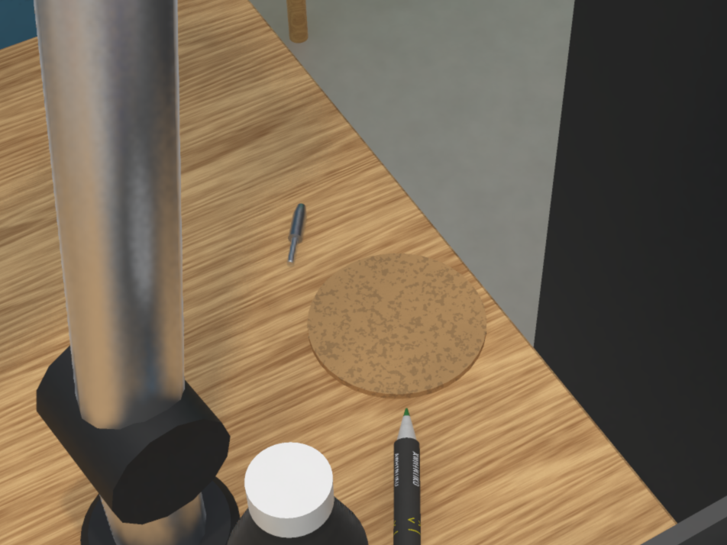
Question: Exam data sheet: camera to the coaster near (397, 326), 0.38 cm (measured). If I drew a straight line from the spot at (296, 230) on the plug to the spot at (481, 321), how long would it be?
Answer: 11.6 cm

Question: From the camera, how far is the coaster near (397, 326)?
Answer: Roughly 71.7 cm. The 0.38 cm figure must have the wrong number or unit.

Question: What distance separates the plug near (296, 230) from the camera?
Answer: 75.7 cm

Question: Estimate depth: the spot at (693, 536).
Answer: 50.5 cm

